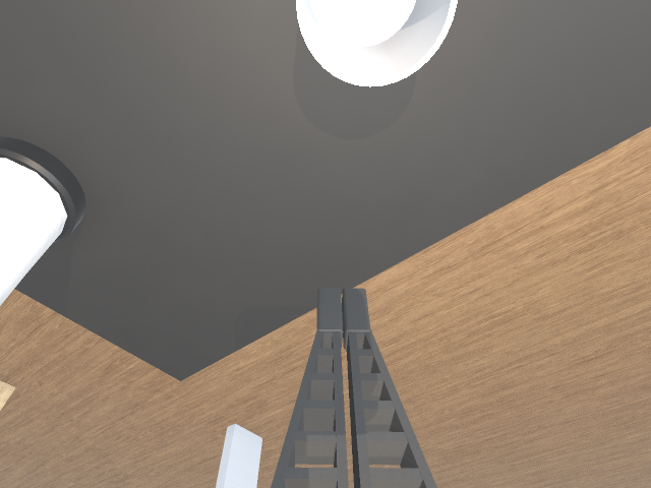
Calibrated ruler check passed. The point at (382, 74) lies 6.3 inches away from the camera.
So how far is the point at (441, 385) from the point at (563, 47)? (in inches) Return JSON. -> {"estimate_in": 65}
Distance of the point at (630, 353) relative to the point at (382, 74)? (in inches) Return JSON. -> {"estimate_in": 72.8}
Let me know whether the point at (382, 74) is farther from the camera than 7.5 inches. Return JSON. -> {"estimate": false}
